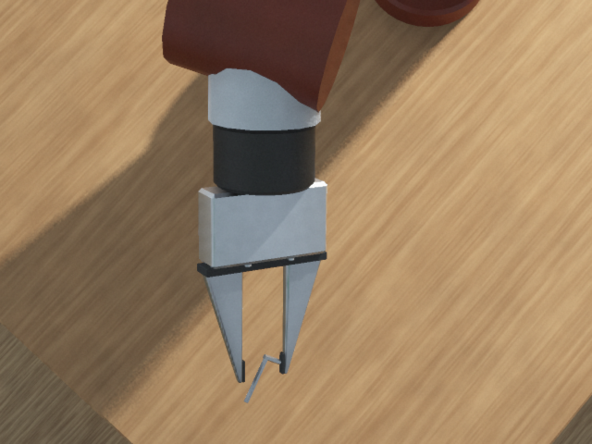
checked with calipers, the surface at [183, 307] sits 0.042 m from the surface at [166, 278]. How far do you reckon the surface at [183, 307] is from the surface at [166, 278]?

0.042 m

